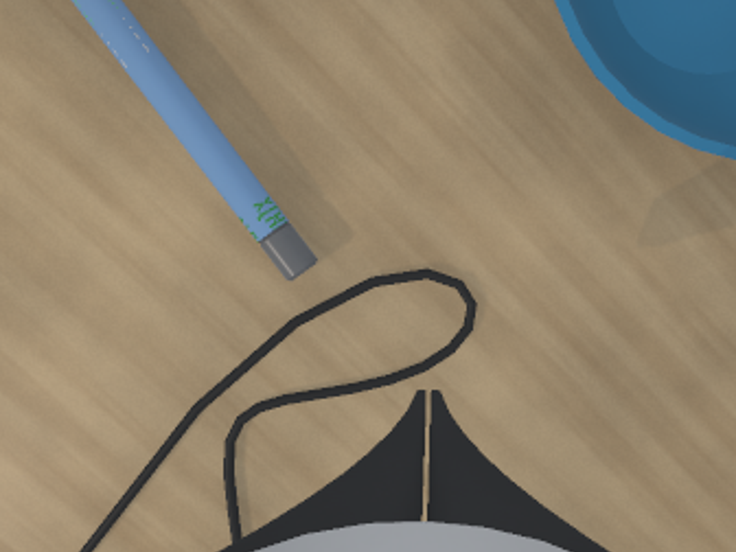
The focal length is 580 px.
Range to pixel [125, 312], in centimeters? 18.3 cm.
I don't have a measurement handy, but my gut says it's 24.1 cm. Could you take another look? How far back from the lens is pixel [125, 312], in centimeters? 18.3 cm.
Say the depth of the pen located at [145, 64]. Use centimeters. 16.2 cm.
